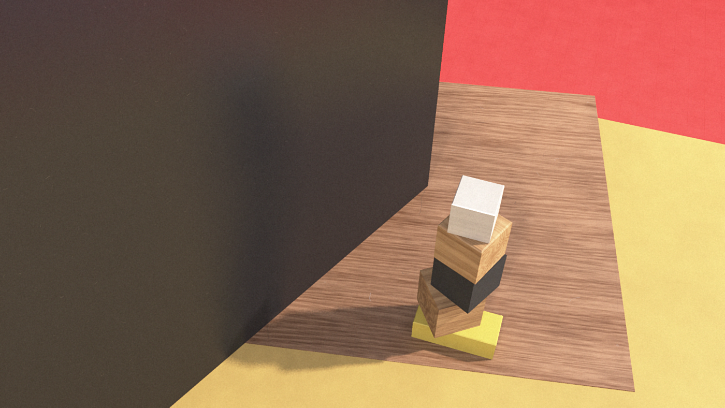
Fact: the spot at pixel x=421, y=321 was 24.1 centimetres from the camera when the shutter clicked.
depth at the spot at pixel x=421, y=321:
24.1 centimetres
